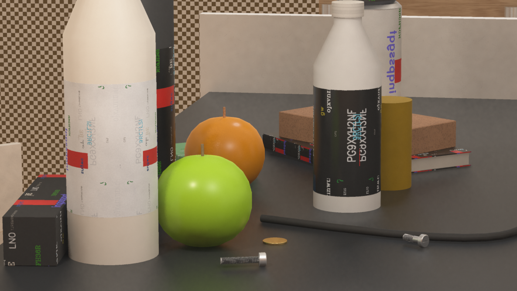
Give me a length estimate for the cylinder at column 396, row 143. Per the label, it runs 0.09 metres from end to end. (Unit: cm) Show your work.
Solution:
Physical span = 9.0 cm (given)
No estimate is needed, so the answer is 9.0 cm.
